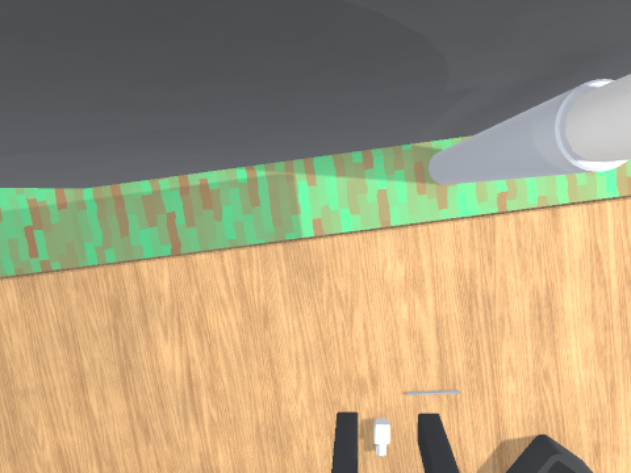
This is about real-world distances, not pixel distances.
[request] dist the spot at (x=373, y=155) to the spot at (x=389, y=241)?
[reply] 65.8 cm.
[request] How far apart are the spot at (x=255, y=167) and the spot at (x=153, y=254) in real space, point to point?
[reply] 37.2 cm.
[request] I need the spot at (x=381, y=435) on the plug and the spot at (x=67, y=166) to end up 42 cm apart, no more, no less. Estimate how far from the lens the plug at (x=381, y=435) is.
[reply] 43.2 cm.
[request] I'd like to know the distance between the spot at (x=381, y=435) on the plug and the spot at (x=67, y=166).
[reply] 64.7 cm.
